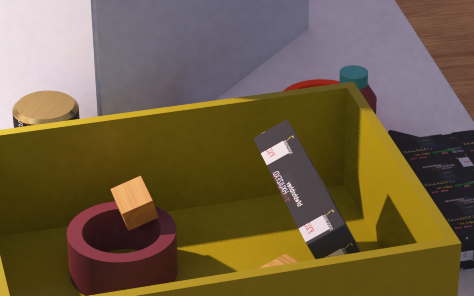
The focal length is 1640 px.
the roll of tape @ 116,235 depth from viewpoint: 1.61 meters
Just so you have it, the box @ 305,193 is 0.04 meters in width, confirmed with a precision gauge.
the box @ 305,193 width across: 0.04 meters
